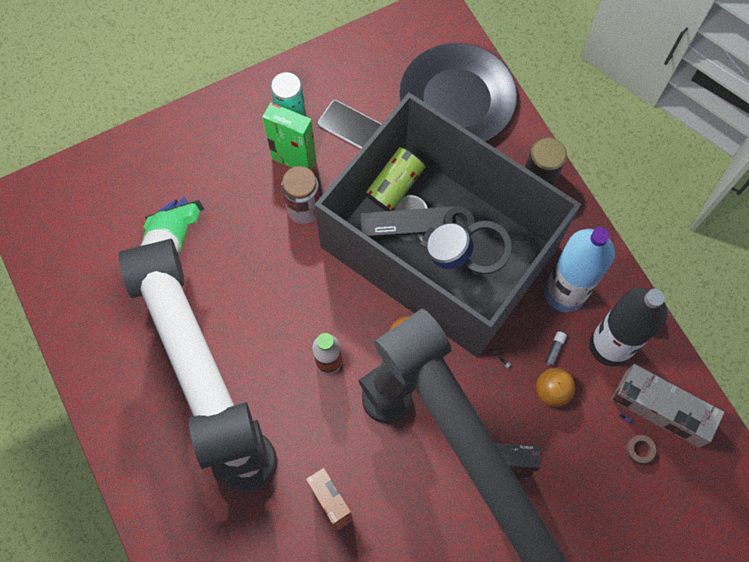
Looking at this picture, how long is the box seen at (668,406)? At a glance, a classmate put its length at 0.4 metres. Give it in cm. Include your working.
Distance from the camera ~ 174.9 cm
Edge pixels: (621, 381), (715, 431)
Size in pixels = sqrt((715 - 621)**2 + (431 - 381)**2) = 106 px
Focal length ~ 920 px
Real size = distance from the camera * size in pixels / focal length = 174.9 * 106 / 920 = 20.2 cm
